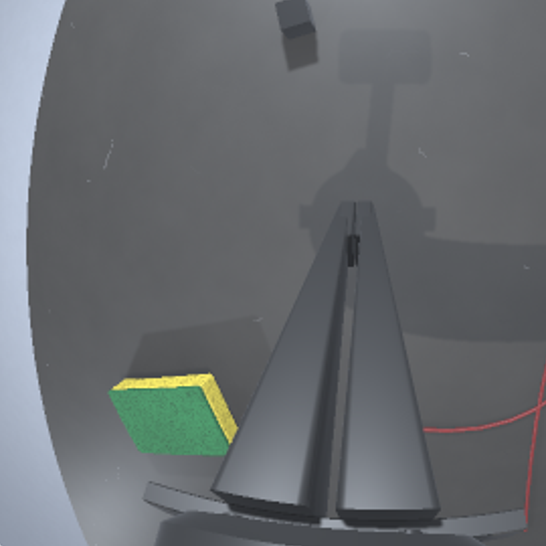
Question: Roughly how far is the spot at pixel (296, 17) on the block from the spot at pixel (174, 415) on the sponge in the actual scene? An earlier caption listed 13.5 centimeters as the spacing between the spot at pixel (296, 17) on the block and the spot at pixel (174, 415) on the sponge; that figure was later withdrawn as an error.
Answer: roughly 34 centimeters

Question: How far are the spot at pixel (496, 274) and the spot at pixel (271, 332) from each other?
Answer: roughly 17.9 centimeters

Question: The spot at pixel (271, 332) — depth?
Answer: roughly 31.9 centimeters

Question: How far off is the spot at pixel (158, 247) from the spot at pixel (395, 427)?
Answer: roughly 28.5 centimeters

